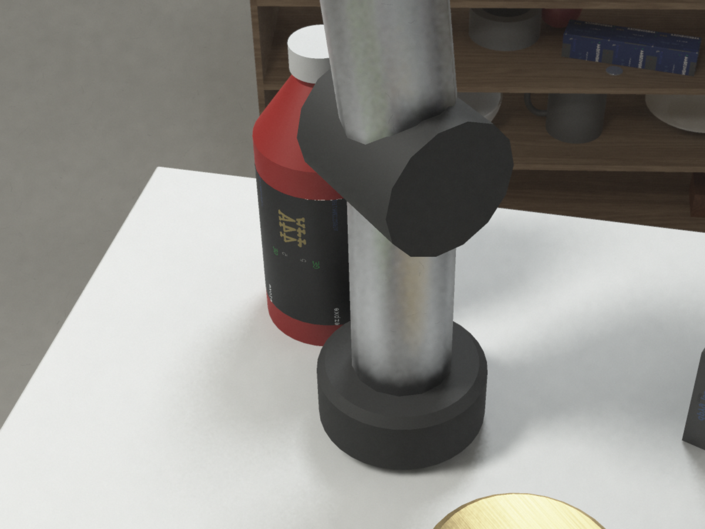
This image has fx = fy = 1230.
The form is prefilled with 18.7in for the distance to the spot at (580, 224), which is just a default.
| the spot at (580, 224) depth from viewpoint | 27.6in |
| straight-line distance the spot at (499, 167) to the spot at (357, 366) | 5in |
